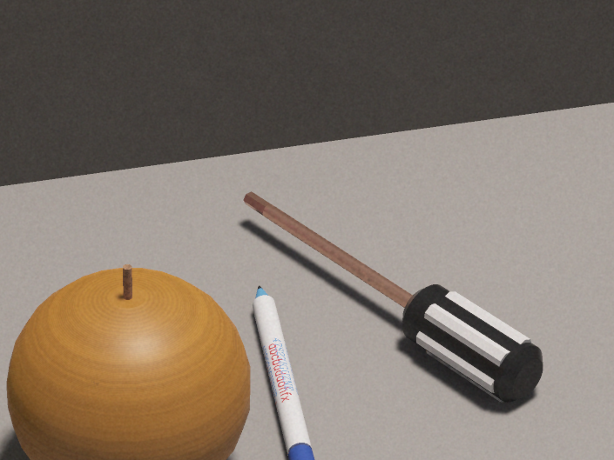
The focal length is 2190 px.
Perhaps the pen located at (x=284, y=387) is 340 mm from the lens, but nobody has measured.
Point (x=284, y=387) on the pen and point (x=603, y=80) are 211 mm apart.
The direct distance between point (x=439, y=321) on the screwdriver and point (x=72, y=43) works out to 159 mm.
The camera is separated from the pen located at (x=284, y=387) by 650 mm.
